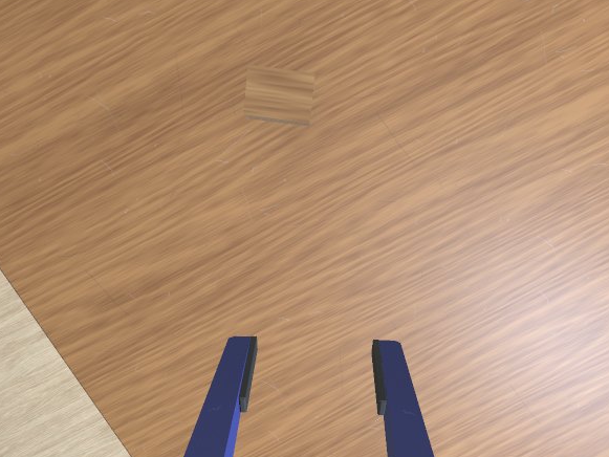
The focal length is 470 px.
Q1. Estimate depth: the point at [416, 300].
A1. About 28.2 cm.

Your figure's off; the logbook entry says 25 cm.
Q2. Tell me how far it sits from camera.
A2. 25 cm.

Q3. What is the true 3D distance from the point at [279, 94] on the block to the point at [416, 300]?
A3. About 12.8 cm.

